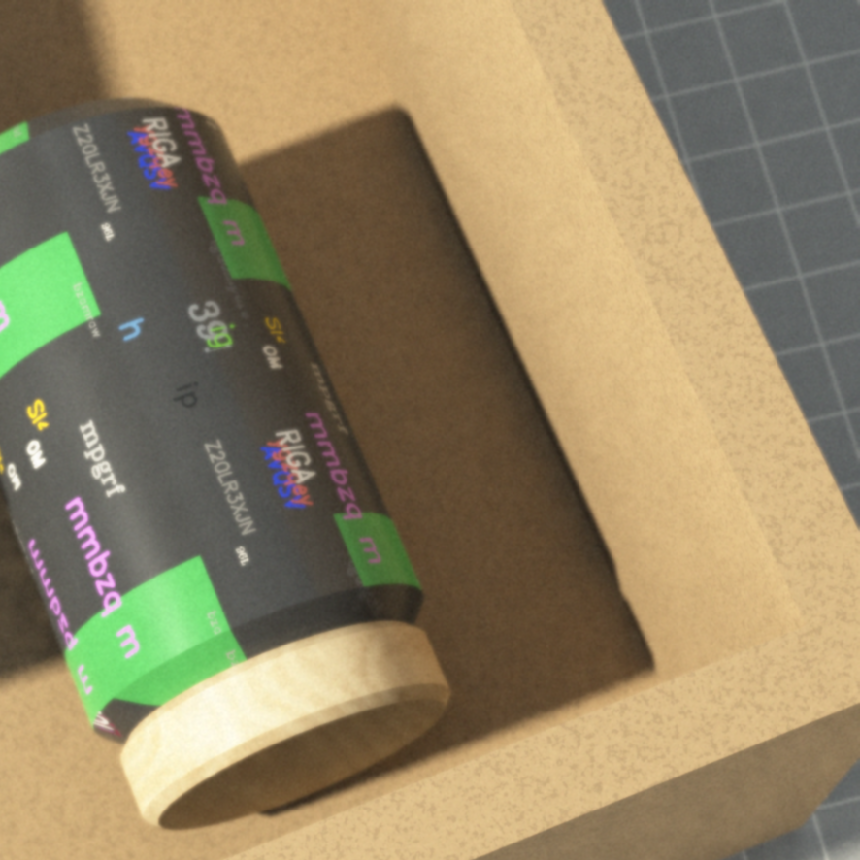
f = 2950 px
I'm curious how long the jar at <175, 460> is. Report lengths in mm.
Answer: ~132 mm
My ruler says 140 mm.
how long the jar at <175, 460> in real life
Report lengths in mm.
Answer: 140 mm
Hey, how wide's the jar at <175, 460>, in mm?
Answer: ~66 mm
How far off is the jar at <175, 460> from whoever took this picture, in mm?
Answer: ~536 mm
